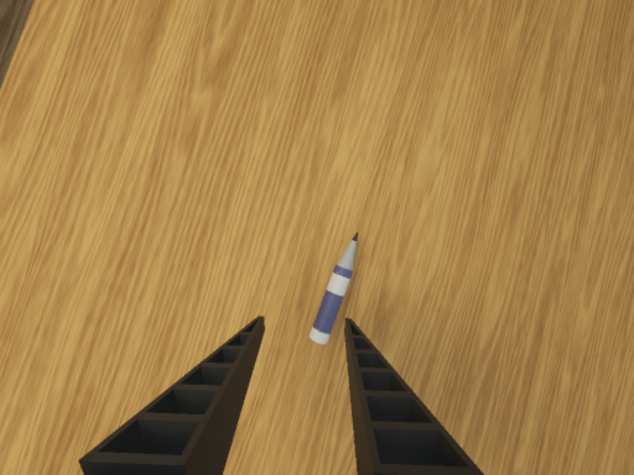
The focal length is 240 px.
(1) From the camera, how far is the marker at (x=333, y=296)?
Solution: 20.4 cm
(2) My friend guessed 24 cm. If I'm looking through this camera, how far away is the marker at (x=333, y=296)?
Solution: 20.4 cm
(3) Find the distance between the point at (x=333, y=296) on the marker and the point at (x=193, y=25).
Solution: 26.4 cm
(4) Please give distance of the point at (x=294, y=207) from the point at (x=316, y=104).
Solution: 9.7 cm
